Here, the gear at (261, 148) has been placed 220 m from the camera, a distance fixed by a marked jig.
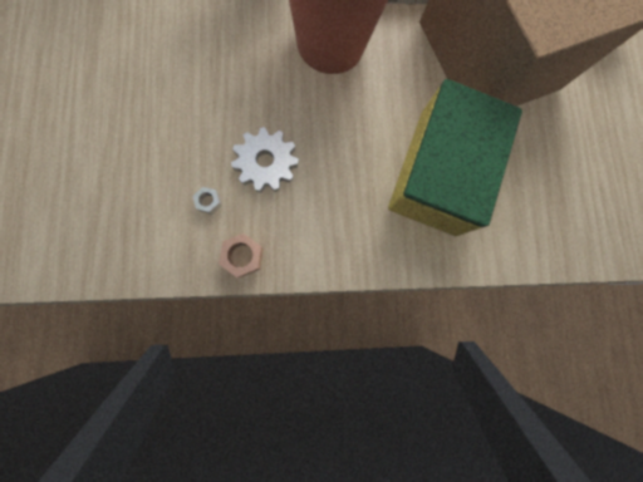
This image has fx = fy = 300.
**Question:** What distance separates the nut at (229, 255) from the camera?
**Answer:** 204 mm

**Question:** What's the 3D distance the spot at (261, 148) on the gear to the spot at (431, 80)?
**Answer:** 150 mm

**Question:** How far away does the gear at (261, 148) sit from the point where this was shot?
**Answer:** That 220 m doesn't fit this picture. I'd estimate 216 mm.

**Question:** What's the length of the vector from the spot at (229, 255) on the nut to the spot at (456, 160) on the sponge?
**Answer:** 162 mm

